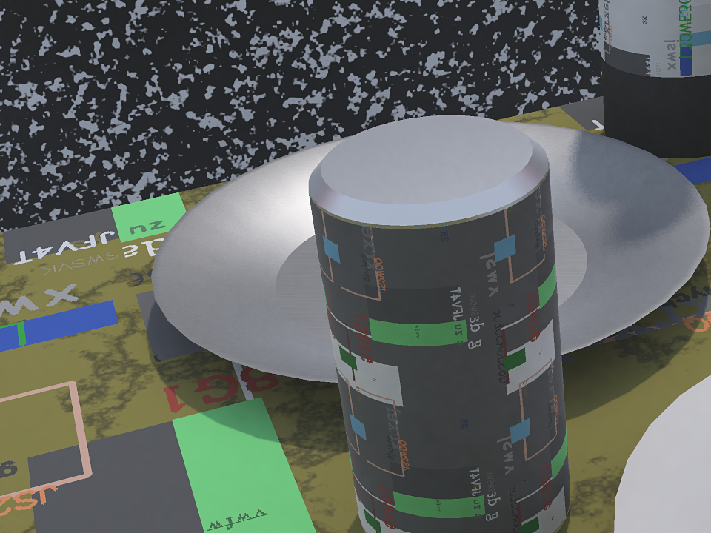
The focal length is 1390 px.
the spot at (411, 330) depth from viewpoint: 0.368 meters
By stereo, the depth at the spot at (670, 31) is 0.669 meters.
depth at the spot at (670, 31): 0.669 meters
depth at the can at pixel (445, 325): 0.399 meters
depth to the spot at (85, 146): 1.035 meters
